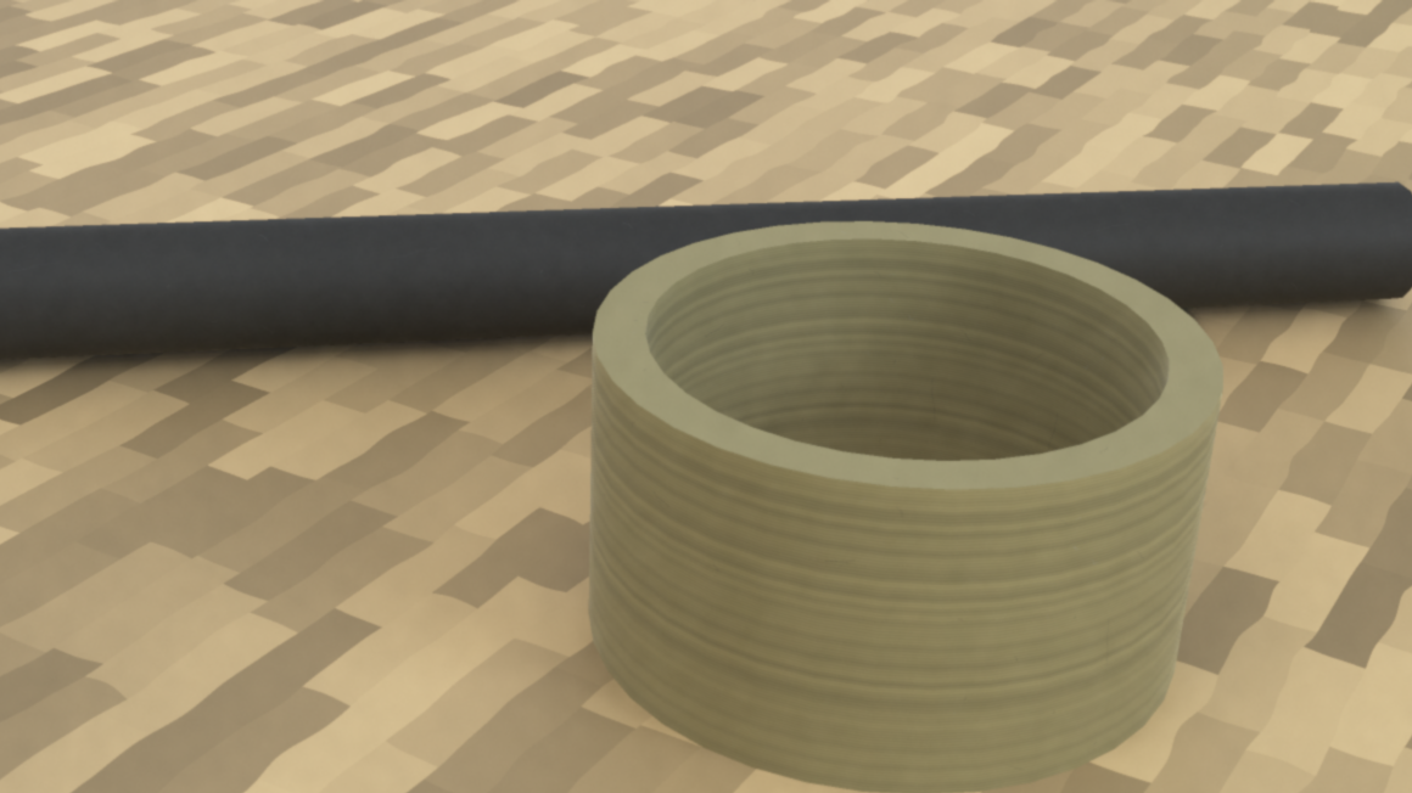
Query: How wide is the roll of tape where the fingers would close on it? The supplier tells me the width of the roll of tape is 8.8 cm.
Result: 8.8 cm.
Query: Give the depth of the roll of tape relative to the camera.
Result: 27.1 cm.
